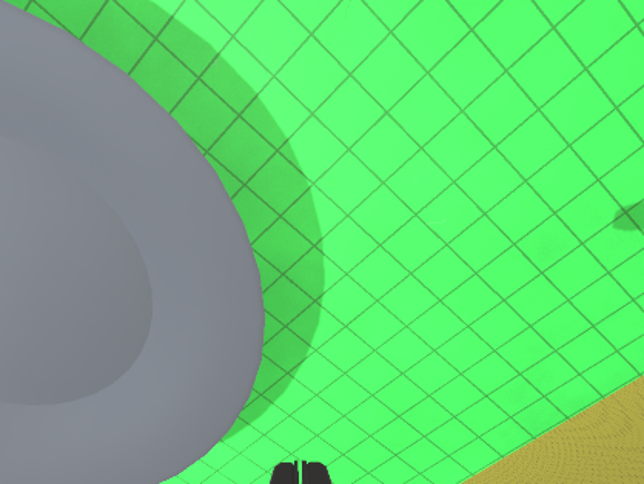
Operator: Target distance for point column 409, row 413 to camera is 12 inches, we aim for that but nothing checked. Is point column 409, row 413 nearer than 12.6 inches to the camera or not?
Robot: Yep
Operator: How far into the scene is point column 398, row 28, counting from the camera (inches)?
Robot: 7.1 inches
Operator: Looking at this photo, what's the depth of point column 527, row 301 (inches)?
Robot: 9.2 inches
